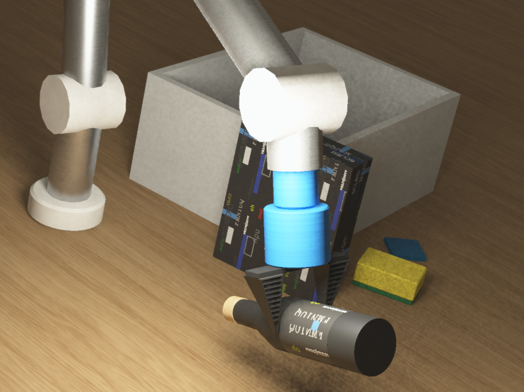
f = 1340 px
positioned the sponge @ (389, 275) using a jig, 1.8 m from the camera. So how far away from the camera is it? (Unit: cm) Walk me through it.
Depth ≈ 180.0 cm (as stated)
Answer: 180.0 cm
